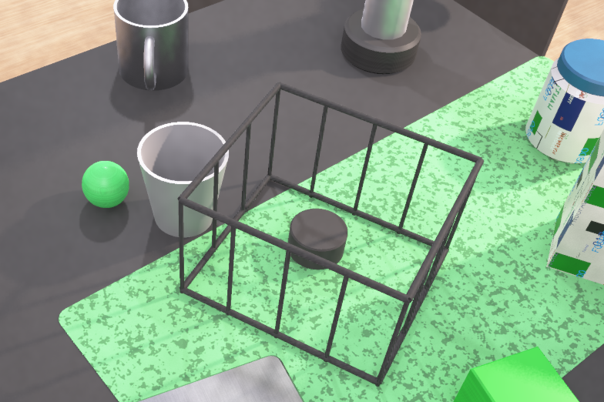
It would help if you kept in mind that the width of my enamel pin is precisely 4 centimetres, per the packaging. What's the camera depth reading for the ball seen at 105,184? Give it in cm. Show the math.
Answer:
Physical span: about 4.2 cm
Edge pixels: (82, 184), (129, 184)
Span in pixels = 129 - 82 = 47 px
Focal length: about 780 px
Distance from the camera = focal length * physical span / span in pixels = 780 * 4.2 / 47 = 69.7 cm
